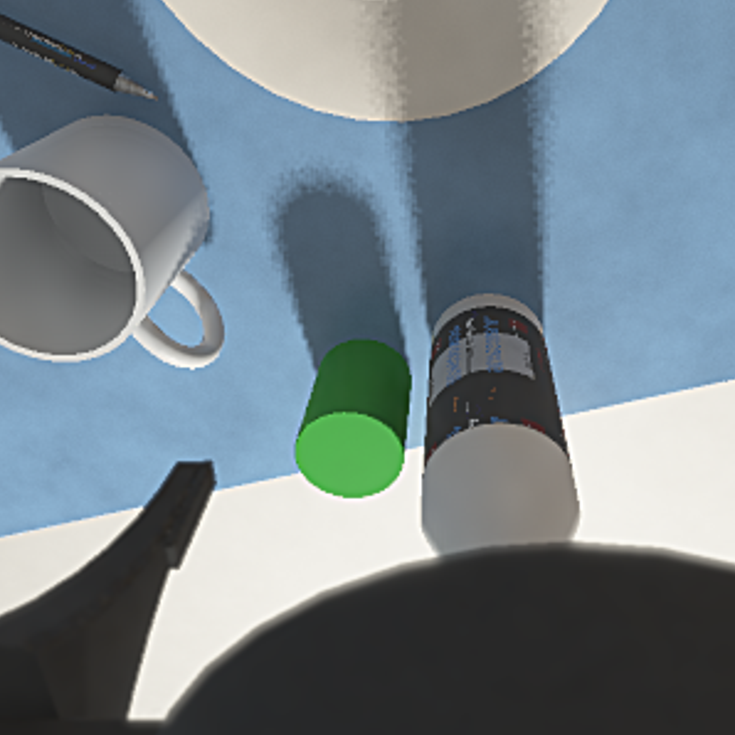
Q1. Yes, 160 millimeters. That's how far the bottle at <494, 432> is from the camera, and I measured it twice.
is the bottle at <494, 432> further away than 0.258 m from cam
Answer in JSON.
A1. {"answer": false}

